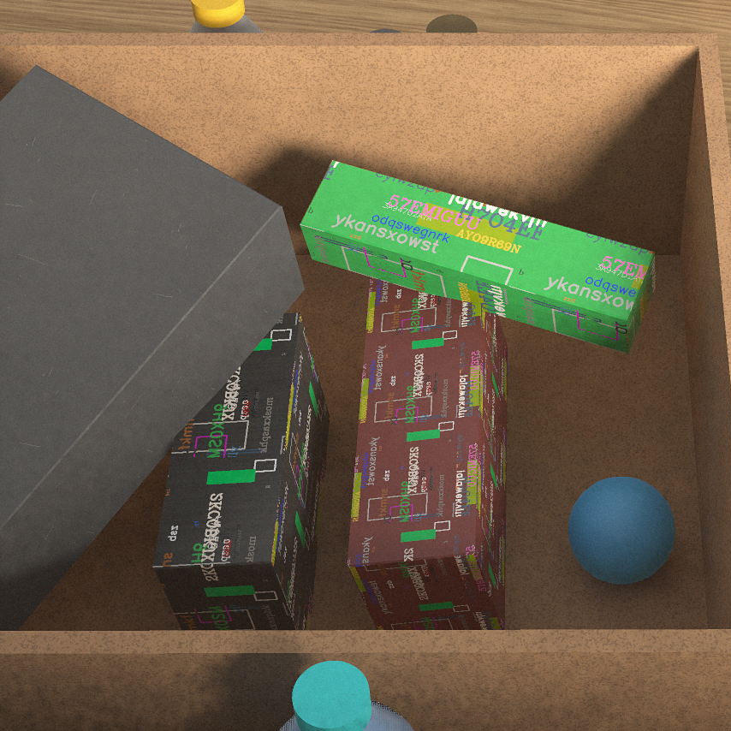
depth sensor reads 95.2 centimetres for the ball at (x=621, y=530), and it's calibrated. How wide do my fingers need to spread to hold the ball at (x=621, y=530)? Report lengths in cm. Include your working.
Distance from the camera ~ 95.2 cm (your figure)
Endpoints: (568, 530), (674, 530)
Apparent size = 674 - 568 = 106 px
Focal length ~ 1770 px
Actual size = distance from the camera * apparent size / focal length = 95.2 * 106 / 1770 = 5.7 cm
